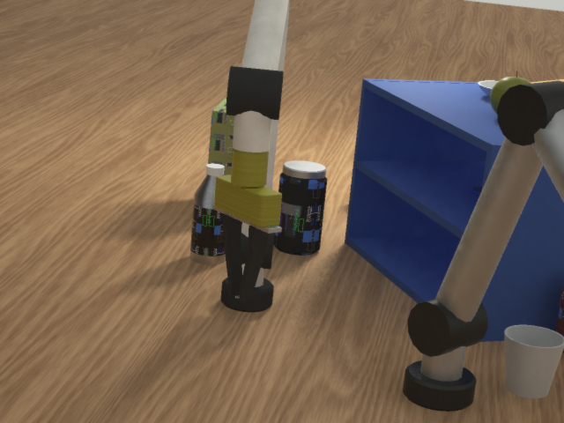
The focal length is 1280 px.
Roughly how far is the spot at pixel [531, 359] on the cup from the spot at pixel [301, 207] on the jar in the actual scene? approx 0.6m
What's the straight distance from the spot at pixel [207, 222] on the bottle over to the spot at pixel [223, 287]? ~0.2m
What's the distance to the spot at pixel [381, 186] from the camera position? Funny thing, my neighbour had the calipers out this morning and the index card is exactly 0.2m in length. About 2.3m from the camera.
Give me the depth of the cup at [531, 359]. I'd estimate 1.7m.
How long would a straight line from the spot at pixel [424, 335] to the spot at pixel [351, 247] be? Roughly 0.7m.
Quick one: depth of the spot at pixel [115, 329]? Close to 1.8m.
